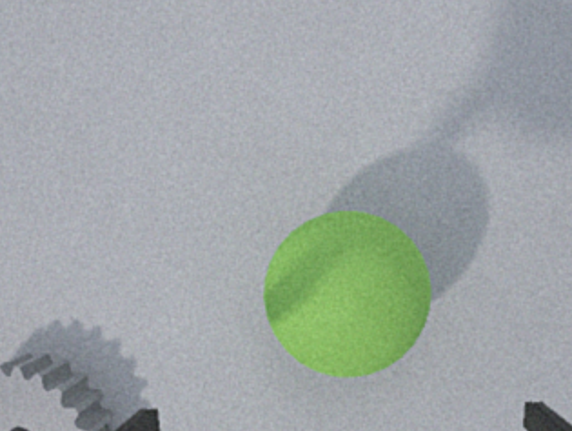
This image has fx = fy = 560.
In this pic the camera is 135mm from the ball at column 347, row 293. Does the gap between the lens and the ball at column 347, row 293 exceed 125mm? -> Yes.
